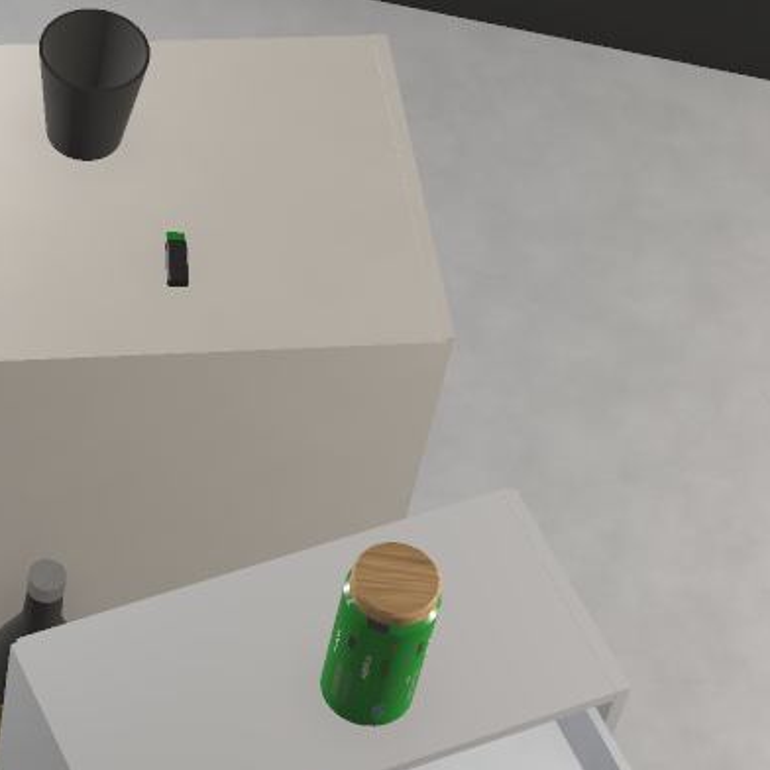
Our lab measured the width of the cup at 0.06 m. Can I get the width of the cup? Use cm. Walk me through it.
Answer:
Real size ~ 6.0 cm (your figure)
Answer: 6.0 cm
